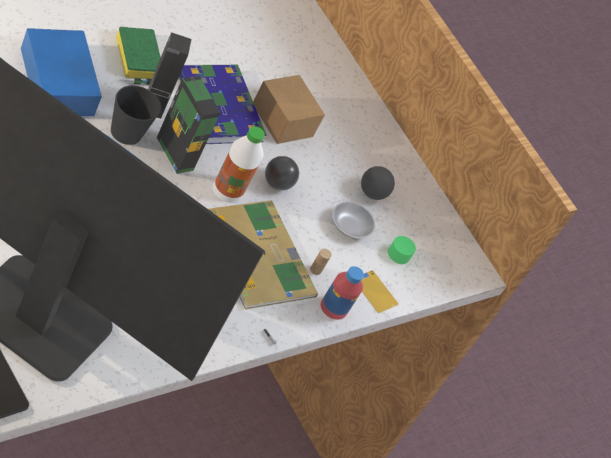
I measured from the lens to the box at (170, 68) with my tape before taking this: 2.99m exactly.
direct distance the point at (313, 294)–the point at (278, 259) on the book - 0.09m.
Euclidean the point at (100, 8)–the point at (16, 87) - 0.86m.
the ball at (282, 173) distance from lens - 3.04m.
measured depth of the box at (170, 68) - 2.99m.
